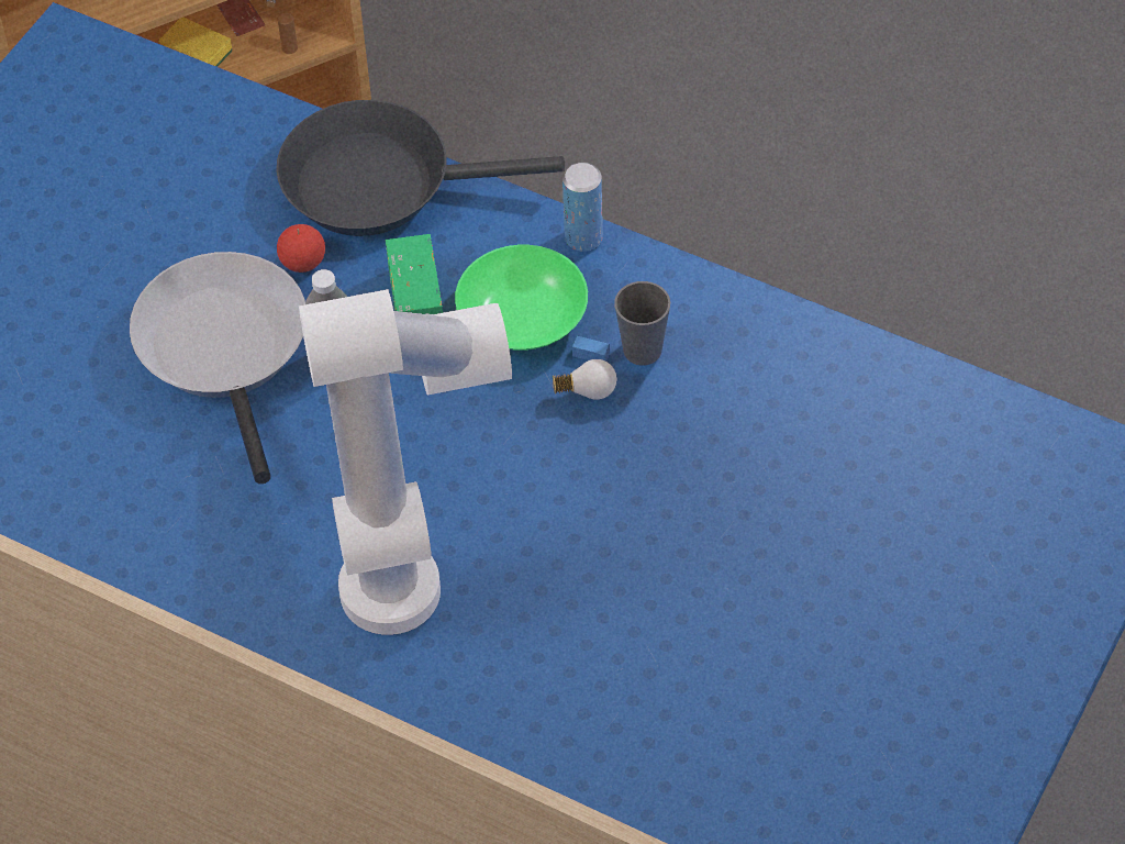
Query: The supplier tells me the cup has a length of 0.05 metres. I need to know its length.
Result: 0.05 metres
